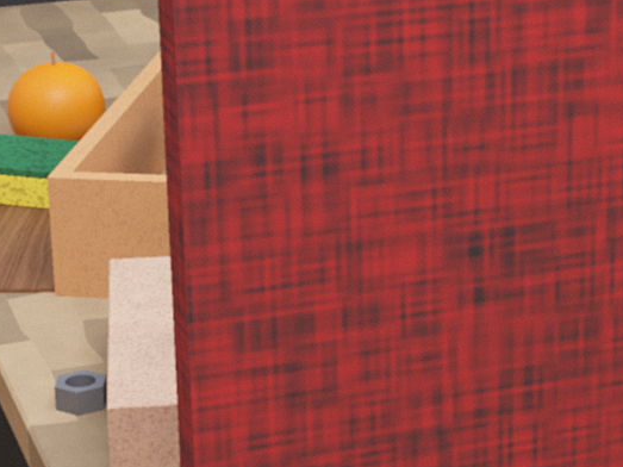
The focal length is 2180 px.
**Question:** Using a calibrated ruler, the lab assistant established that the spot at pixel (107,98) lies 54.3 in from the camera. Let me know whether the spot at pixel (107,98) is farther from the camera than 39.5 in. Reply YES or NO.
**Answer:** YES

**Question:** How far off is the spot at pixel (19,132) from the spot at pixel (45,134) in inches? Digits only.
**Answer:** 0.7

